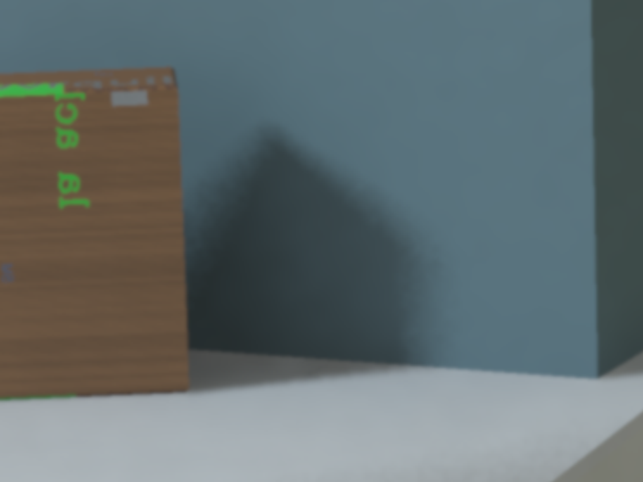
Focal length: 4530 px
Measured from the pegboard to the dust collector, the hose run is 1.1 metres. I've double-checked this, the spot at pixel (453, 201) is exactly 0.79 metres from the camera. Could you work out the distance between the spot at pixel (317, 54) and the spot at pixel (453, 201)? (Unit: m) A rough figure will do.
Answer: Approx. 0.04 metres.
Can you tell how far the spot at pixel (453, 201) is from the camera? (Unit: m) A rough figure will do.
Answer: 0.79 metres.
